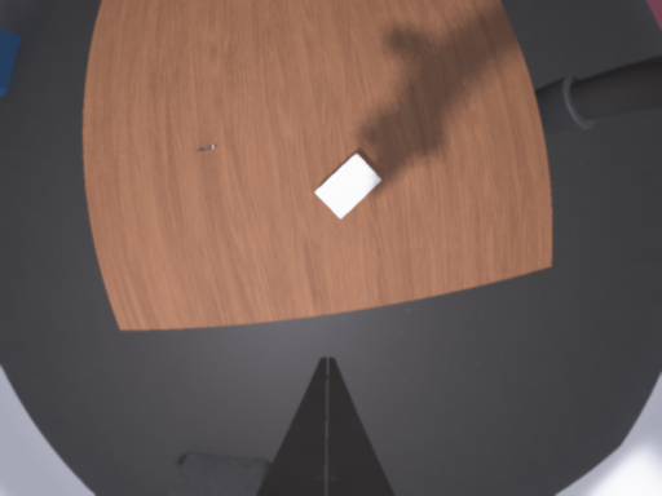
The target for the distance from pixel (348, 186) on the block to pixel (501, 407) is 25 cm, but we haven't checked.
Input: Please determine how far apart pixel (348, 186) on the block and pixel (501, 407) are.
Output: ~166 cm.
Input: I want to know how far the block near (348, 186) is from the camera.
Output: ~27 cm.
